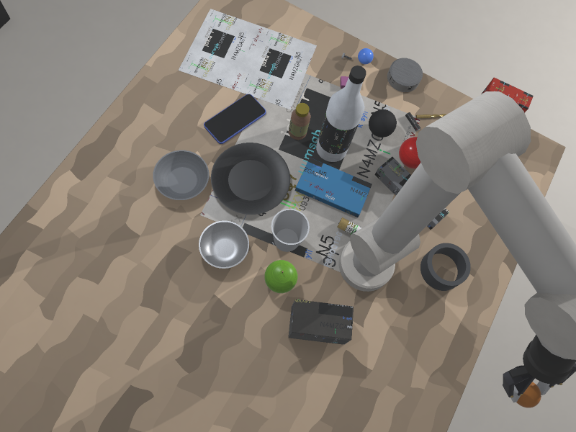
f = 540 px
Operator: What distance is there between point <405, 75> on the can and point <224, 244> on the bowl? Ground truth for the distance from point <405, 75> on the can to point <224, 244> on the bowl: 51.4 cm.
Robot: 51.4 cm
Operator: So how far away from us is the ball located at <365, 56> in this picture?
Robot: About 111.8 cm
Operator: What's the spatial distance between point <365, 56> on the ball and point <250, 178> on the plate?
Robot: About 36.3 cm
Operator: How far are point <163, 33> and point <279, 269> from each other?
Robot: About 123.9 cm
